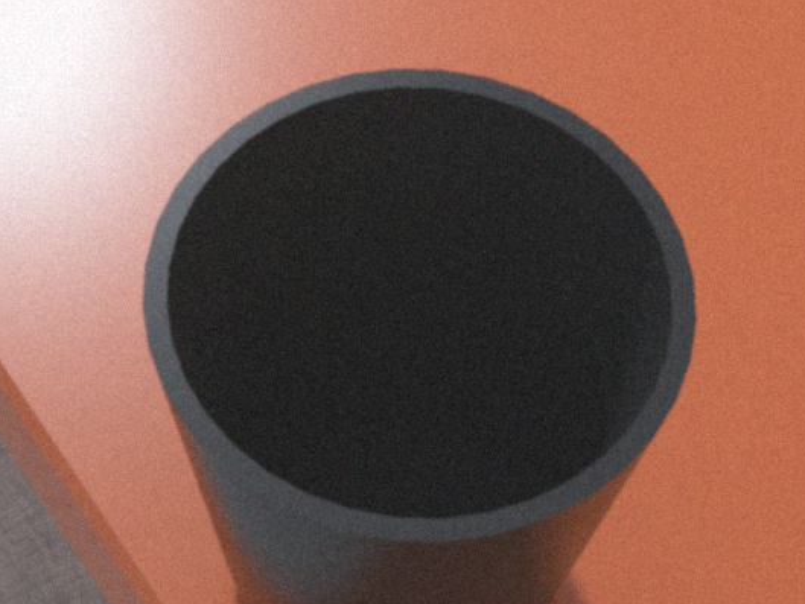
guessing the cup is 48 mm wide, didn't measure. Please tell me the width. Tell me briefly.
67 mm wide.
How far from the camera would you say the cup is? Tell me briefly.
Somewhere near 363 mm.
